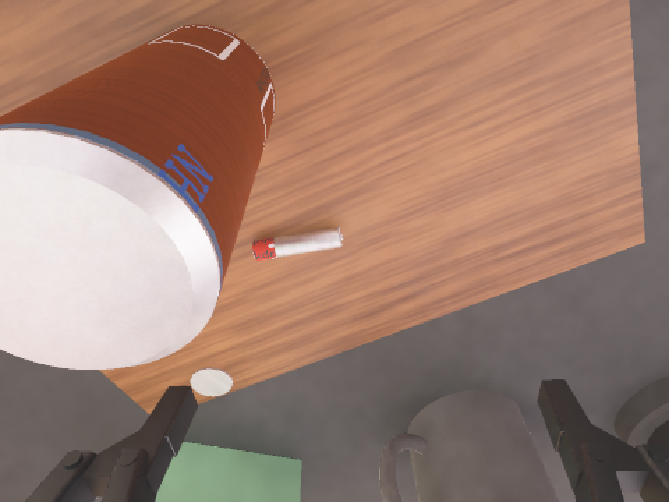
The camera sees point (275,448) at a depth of 33.8 cm.
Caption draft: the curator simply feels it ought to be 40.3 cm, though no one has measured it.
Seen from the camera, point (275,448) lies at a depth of 33.8 cm.
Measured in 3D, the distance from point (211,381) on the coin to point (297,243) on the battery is 12.1 cm.
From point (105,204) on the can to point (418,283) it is 20 cm.
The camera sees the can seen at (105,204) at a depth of 7.8 cm.
